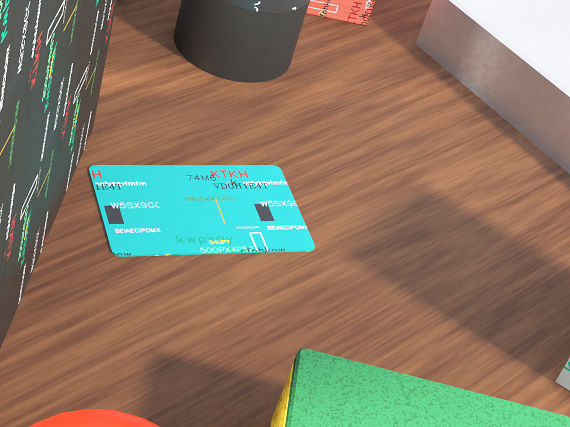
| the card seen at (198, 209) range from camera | 50 cm |
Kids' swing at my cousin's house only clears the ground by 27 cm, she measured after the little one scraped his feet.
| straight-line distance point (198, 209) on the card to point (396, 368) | 11 cm |
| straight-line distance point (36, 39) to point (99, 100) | 22 cm |
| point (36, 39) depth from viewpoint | 32 cm |
